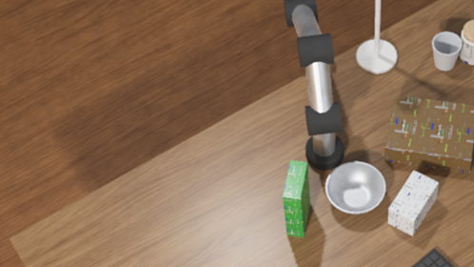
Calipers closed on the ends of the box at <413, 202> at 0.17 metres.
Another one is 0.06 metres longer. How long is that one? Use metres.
0.23 metres
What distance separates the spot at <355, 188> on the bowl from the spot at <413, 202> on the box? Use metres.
roughly 0.21 metres
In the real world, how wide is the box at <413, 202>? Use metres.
roughly 0.1 metres
